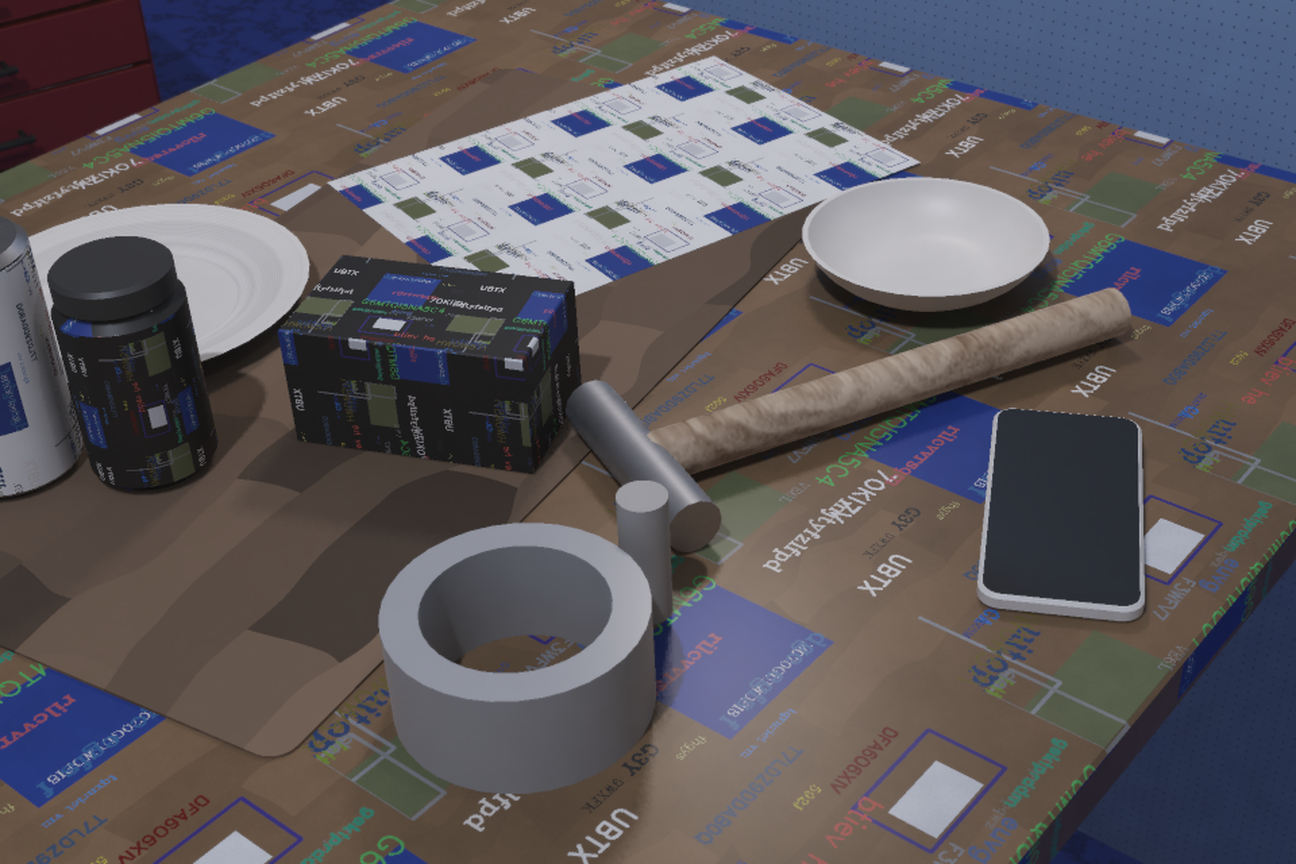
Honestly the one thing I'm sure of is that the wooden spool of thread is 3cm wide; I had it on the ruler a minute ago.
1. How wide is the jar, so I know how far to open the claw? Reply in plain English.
Measured across, the jar comes to 5.8cm.
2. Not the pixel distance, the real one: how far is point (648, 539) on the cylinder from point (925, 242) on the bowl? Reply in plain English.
A string stretched from point (648, 539) on the cylinder to point (925, 242) on the bowl would measure 35.3cm.
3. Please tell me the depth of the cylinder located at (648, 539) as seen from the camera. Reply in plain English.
Relative to the camera, the cylinder located at (648, 539) sits at a depth of 73.9cm.
